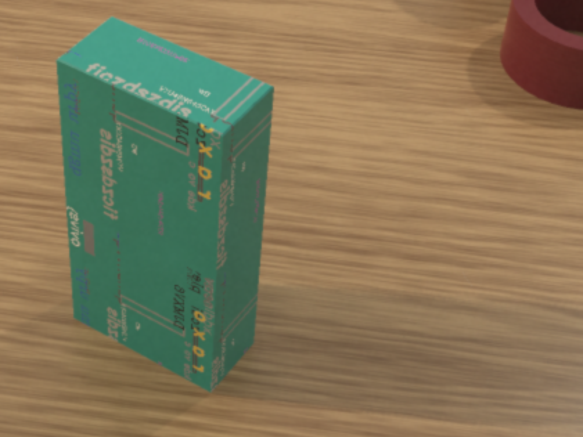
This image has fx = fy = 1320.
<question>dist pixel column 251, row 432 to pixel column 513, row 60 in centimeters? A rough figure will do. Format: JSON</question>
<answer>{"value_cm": 36}</answer>
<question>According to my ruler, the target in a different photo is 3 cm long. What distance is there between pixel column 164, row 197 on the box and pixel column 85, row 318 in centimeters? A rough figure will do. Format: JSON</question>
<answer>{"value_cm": 13}</answer>
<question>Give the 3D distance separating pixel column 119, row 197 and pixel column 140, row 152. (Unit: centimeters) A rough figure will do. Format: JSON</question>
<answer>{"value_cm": 4}</answer>
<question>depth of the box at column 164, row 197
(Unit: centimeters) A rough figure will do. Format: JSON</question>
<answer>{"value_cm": 62}</answer>
